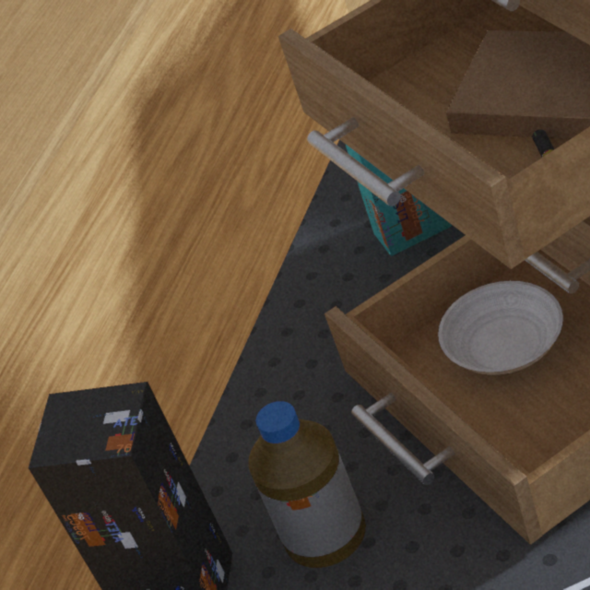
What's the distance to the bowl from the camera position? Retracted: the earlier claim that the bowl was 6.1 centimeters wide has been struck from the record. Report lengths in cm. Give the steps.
Actual span ≈ 10.6 cm
Endpoints: (442, 347), (561, 308)
Span in pixels = √((561 - 442)² + (347 - 308)²) = 125 px
Focal length ≈ 1580 px
Depth = focal length · actual span / span in pixels = 1580 · 10.6 / 125 = 134.0 cm
